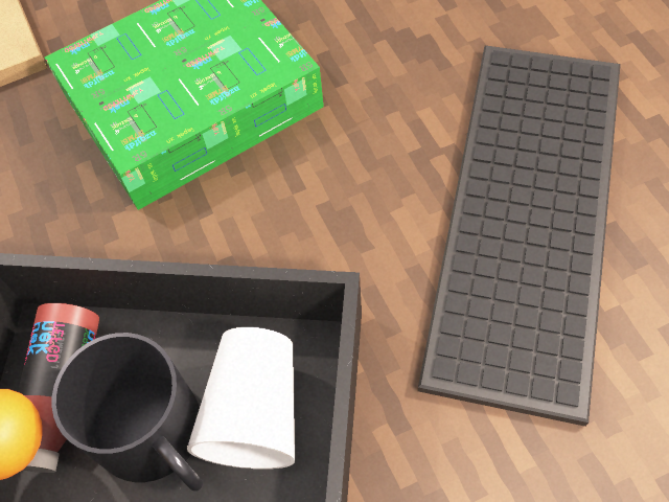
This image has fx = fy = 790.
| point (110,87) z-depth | 71.8 cm |
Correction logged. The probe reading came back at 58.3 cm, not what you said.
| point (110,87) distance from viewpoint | 58.3 cm |
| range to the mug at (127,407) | 50.9 cm |
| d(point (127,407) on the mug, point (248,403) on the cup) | 10.5 cm |
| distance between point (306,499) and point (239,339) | 10.5 cm |
